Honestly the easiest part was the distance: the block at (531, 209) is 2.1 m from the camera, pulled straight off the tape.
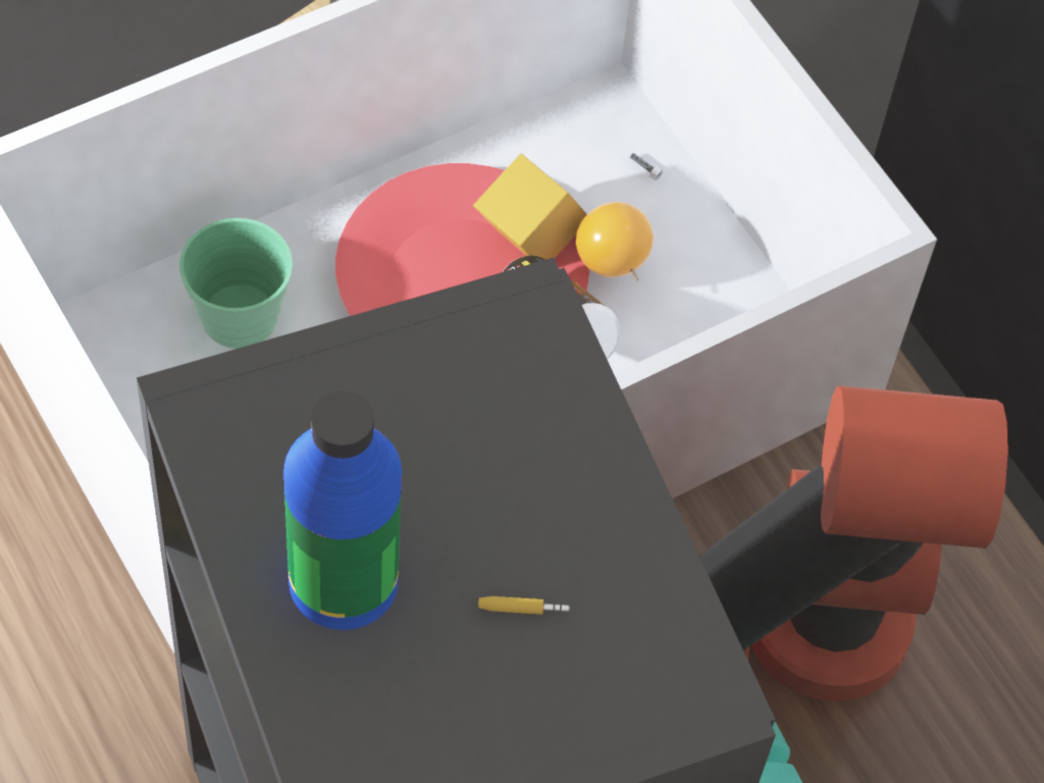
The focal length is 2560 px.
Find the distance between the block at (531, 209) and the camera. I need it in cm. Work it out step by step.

Distance = 210.0 cm, as given
Answer: 210.0 cm
